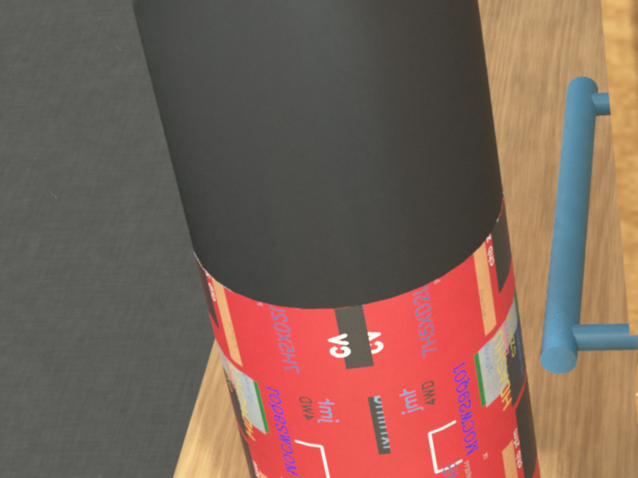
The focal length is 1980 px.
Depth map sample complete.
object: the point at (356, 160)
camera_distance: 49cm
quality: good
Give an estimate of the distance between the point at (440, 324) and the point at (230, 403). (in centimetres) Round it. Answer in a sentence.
The Euclidean distance from the point at (440, 324) to the point at (230, 403) measures 22cm.
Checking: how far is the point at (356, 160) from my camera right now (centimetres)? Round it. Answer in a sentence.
Relative to the camera, the point at (356, 160) sits at a depth of 49cm.
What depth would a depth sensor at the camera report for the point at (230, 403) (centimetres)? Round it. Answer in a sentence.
The distance from the camera to the point at (230, 403) is 73cm.
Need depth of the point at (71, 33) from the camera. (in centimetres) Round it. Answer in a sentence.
The point at (71, 33) is at a depth of 267cm.
